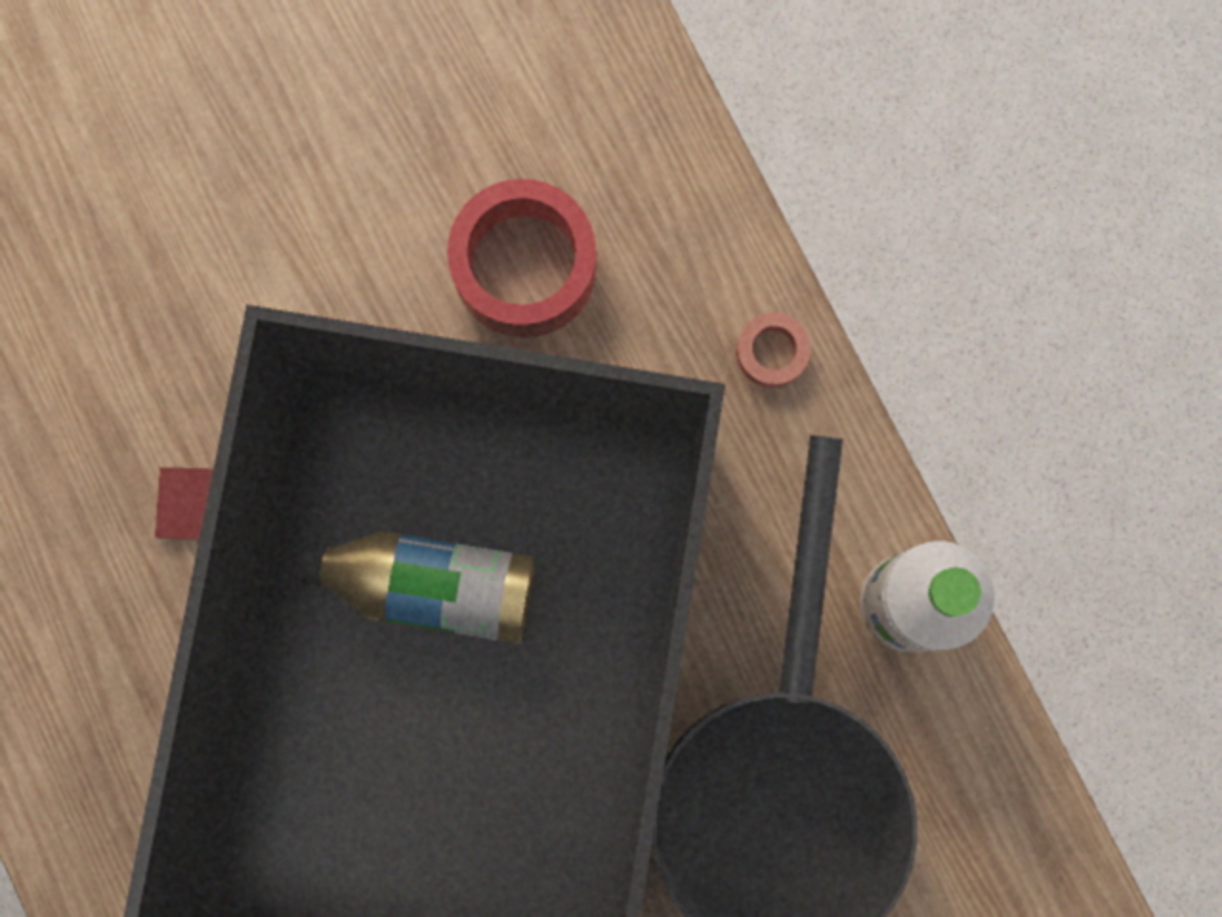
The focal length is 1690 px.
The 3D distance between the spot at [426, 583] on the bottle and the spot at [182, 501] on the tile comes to 20 centimetres.
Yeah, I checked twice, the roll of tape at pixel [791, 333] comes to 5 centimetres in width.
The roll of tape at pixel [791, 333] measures 5 centimetres across.
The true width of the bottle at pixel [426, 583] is 6 centimetres.
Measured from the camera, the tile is 119 centimetres away.
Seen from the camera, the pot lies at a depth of 117 centimetres.
